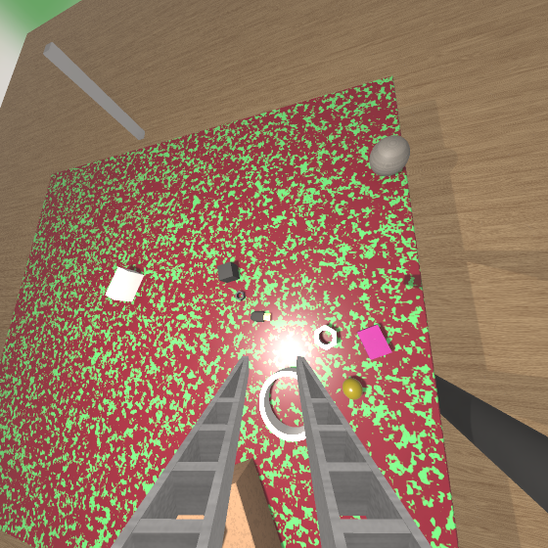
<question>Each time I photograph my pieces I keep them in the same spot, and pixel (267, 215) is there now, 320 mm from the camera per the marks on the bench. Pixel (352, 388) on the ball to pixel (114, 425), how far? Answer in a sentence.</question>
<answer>I get 356 mm.</answer>
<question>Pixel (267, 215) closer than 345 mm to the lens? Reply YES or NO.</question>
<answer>YES</answer>
